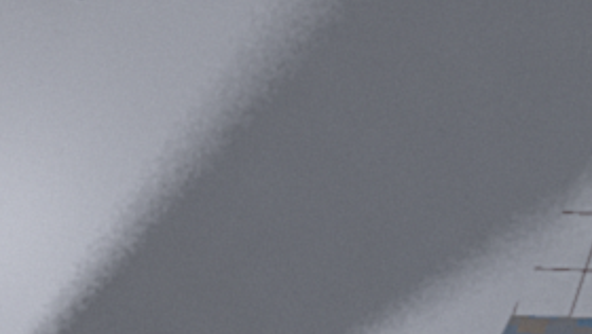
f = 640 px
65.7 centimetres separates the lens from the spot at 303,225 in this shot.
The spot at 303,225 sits 65.7 centimetres from the camera.
